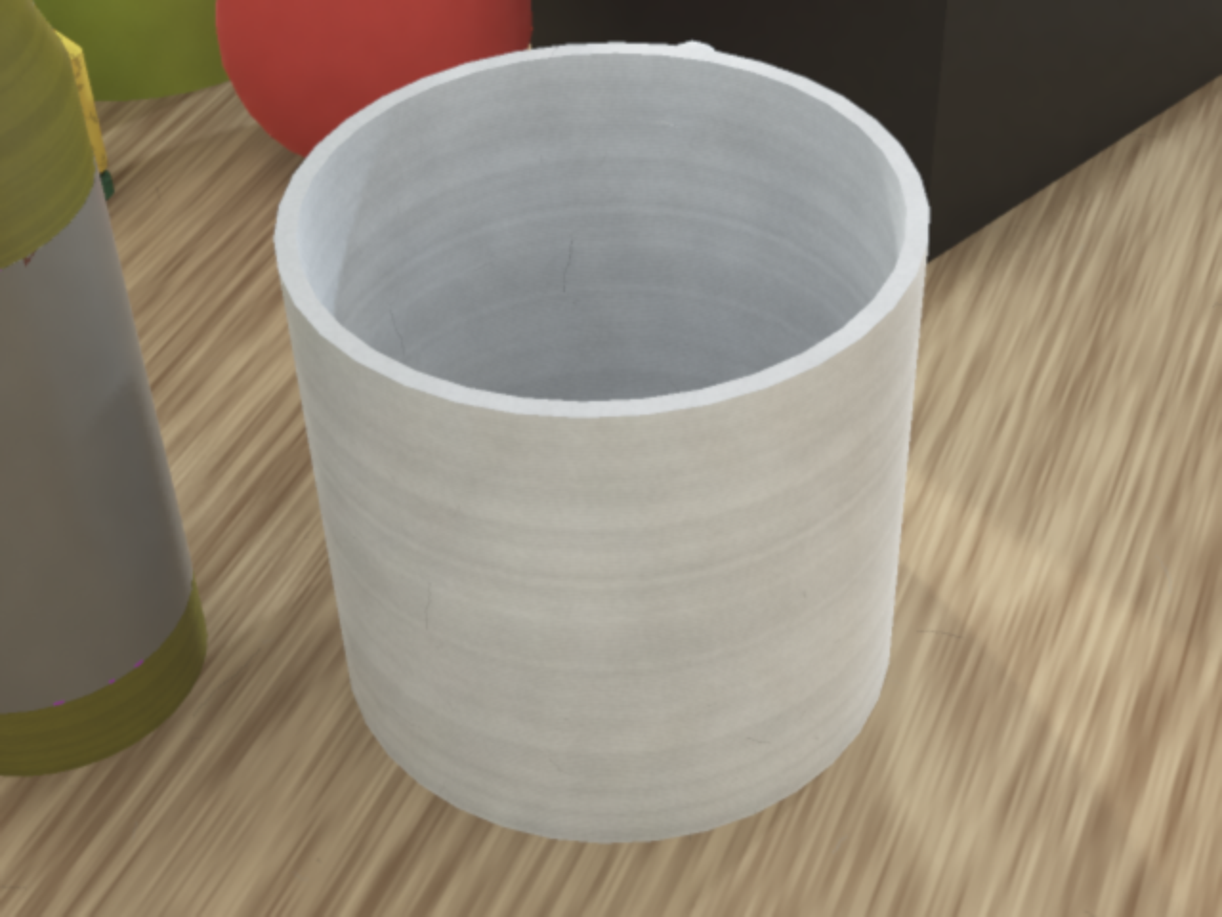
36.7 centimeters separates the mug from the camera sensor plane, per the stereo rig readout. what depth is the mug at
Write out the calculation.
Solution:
Depth: about 36.7 cm (your figure)
Answer: 36.7 cm
